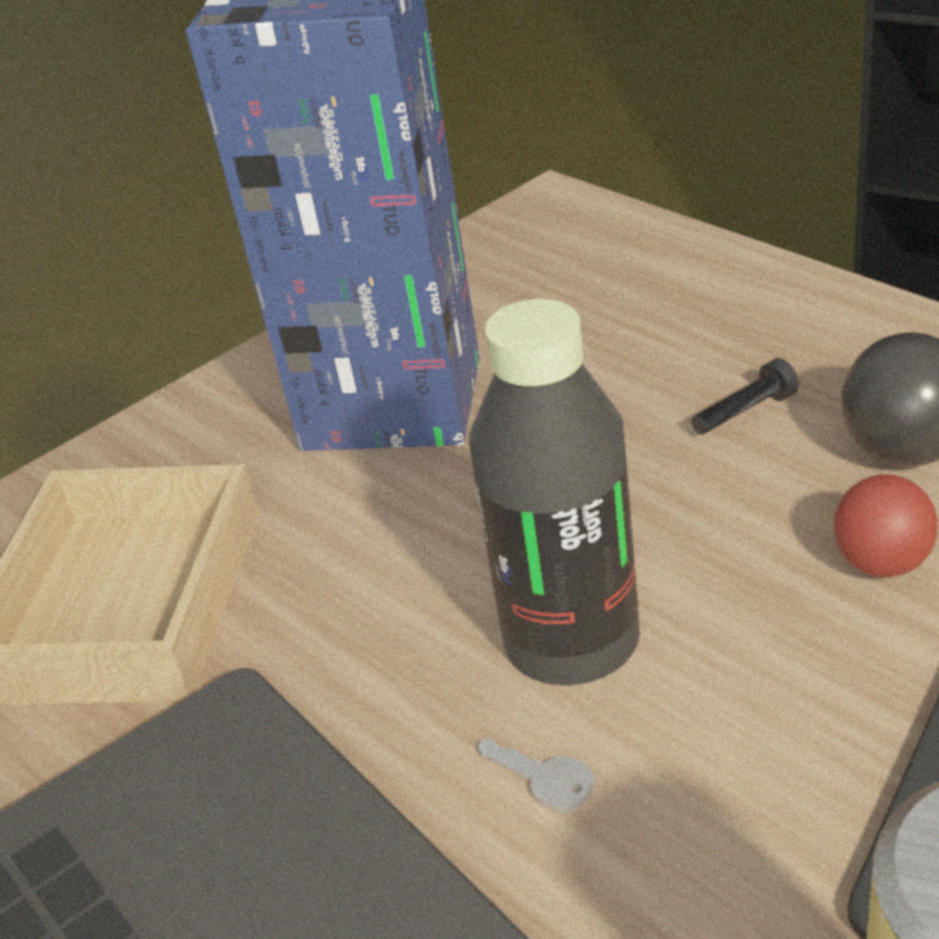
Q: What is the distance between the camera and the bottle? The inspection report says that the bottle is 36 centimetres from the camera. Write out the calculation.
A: Depth = 36.0 cm (given)
Answer: 36.0 cm
